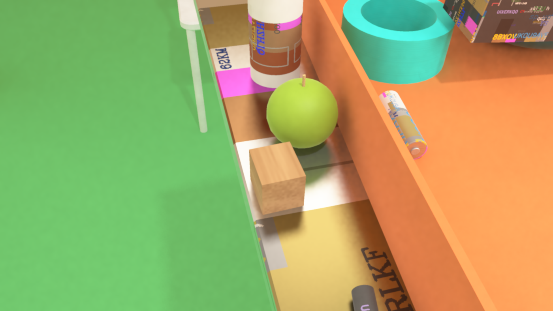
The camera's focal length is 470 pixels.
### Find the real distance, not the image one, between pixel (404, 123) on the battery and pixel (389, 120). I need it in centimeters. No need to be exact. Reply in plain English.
A straight line from pixel (404, 123) on the battery to pixel (389, 120) would be 8 centimeters long.

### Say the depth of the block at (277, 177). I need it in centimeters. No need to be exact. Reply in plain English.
The camera depth at the block at (277, 177) is 33 centimeters.

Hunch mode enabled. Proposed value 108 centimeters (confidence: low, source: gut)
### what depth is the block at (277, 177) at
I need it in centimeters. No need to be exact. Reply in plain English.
Relative to the camera, the block at (277, 177) sits at a depth of 33 centimeters.

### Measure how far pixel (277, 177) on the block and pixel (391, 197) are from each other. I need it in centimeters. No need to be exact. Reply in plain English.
A string stretched from pixel (277, 177) on the block to pixel (391, 197) would measure 8 centimeters.

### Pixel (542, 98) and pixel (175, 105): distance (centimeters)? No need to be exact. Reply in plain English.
As the crow flies, pixel (542, 98) to pixel (175, 105) is 163 centimeters.

